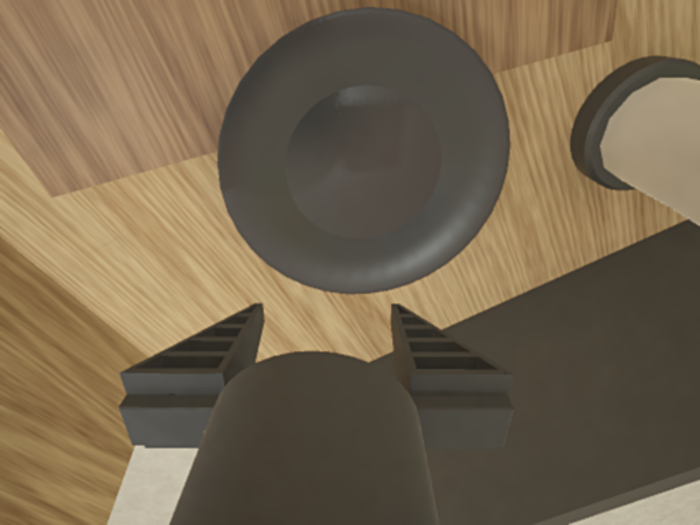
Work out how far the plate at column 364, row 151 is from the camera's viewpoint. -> Along the camera's viewing axis, the plate at column 364, row 151 is 27.9 centimetres out.
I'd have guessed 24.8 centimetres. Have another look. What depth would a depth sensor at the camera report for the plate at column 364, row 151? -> Relative to the camera, the plate at column 364, row 151 sits at a depth of 27.9 centimetres.
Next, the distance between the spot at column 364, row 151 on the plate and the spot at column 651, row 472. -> The direct distance between the spot at column 364, row 151 on the plate and the spot at column 651, row 472 works out to 29.3 centimetres.
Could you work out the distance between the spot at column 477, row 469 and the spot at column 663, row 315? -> Going straight from the spot at column 477, row 469 to the spot at column 663, row 315 covers 20.8 centimetres.
